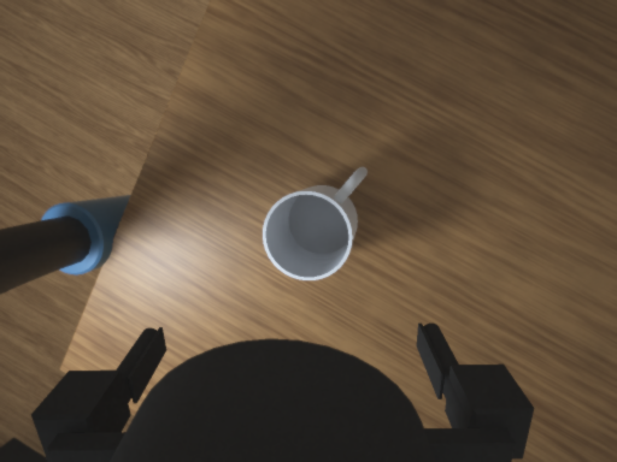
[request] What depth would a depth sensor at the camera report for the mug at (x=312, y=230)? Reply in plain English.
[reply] It's about 42.9 centimeters away.
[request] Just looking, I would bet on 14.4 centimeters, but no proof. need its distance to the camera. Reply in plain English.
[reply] The depth is 42.9 centimeters.
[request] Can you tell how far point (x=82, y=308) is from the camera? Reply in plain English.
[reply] Looks like 154.4 centimeters.
